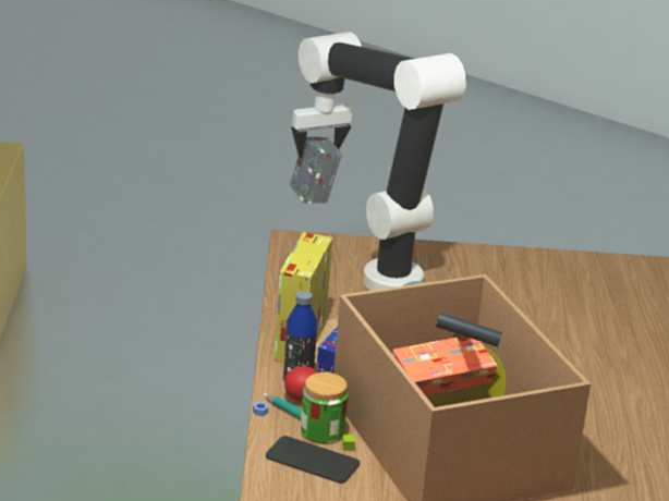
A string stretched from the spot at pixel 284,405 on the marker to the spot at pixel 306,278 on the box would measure 0.25 m.
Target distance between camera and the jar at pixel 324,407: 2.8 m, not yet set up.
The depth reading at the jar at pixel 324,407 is 3.06 m.
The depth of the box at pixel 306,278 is 3.24 m.
